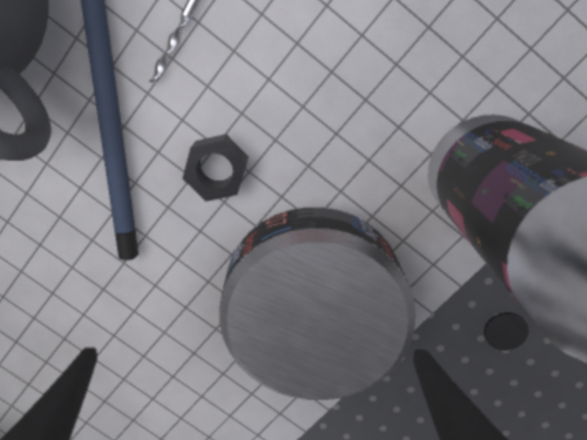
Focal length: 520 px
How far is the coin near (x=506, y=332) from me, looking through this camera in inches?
10.5 in
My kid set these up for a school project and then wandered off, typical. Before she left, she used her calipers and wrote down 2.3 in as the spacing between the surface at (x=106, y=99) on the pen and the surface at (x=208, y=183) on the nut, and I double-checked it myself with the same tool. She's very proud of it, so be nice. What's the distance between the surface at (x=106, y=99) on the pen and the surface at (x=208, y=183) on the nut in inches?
2.3 in
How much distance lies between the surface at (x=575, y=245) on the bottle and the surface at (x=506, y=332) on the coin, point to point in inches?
5.9 in
